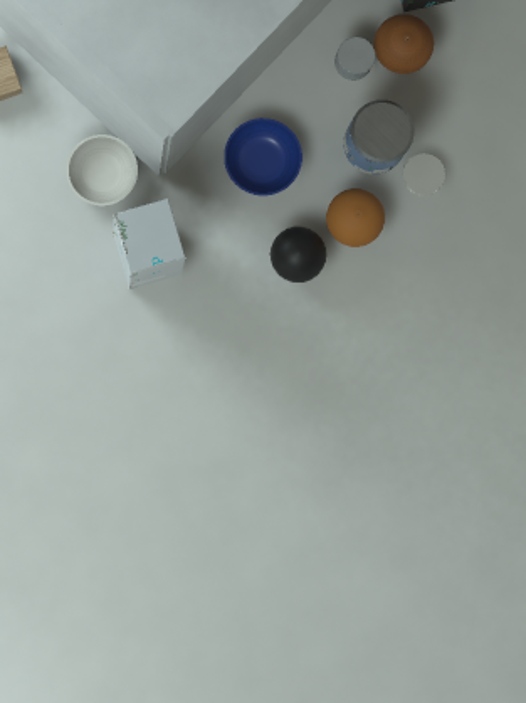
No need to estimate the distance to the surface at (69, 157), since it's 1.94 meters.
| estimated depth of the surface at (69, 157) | 1.94 meters |
